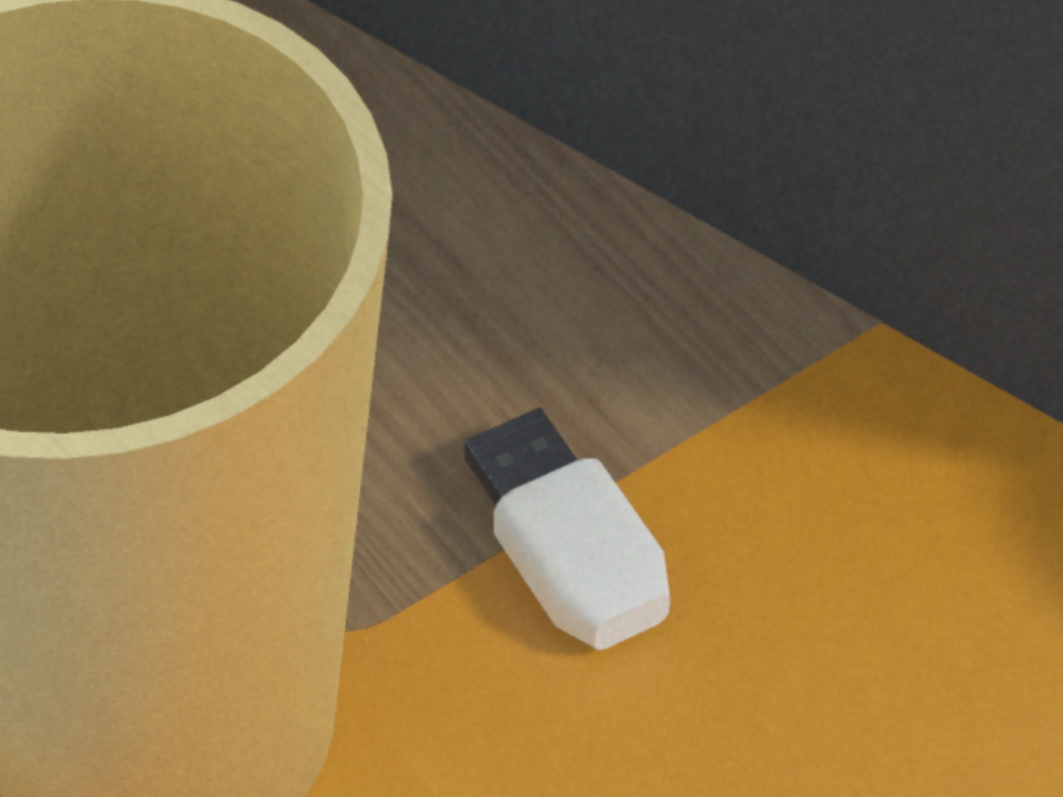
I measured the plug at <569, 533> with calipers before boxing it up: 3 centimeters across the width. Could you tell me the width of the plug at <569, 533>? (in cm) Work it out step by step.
True size = 3.0 cm (given)
Answer: 3.0 cm
